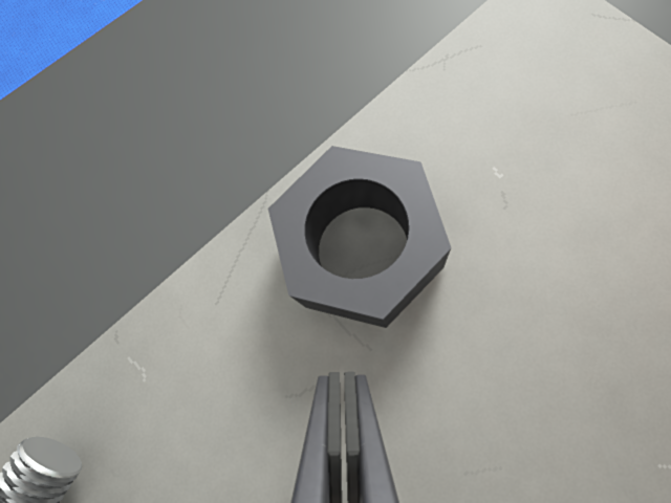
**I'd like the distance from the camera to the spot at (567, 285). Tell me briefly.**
Estimated at 12.1cm.

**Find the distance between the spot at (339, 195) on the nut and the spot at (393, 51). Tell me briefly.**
I get 5.7cm.

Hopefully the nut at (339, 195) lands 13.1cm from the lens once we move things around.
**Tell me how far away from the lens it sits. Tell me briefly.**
Approximately 12.2cm.

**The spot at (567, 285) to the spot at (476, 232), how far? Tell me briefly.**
Roughly 2.6cm.

